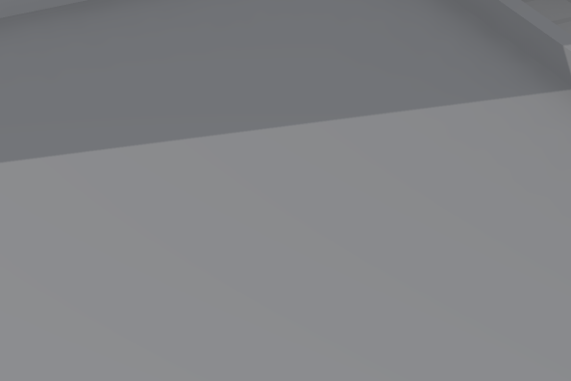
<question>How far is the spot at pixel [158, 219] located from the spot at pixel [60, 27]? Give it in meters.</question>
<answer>About 0.095m.</answer>
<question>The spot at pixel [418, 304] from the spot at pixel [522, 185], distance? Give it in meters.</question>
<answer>About 0.051m.</answer>
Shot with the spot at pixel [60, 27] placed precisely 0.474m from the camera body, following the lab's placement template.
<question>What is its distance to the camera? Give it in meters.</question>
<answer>0.474m.</answer>
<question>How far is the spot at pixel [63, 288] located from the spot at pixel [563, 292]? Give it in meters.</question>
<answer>About 0.095m.</answer>
